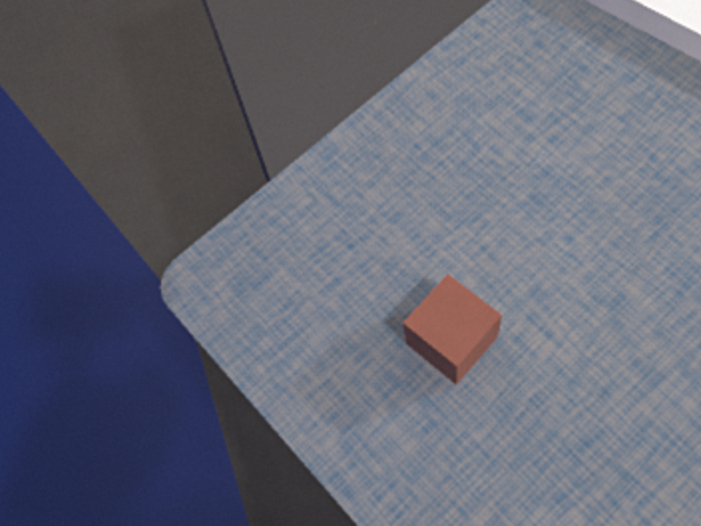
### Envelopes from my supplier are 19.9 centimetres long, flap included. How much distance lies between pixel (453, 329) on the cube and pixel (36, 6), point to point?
It comes to 147.9 centimetres.

